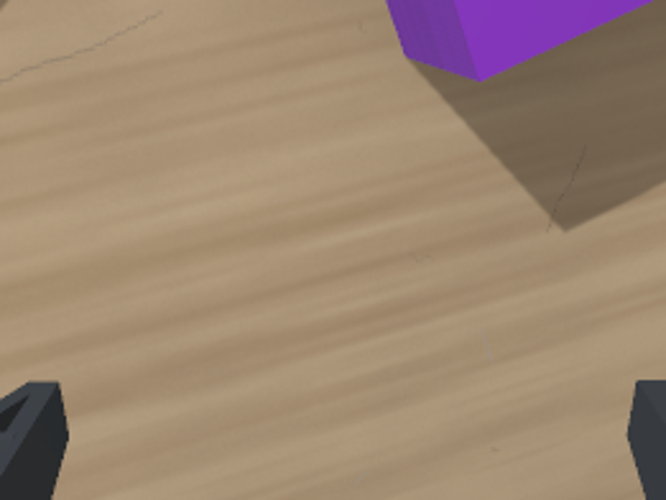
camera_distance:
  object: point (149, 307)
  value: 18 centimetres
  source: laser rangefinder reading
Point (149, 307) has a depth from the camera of 18 centimetres.
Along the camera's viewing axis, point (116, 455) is 18.8 centimetres out.
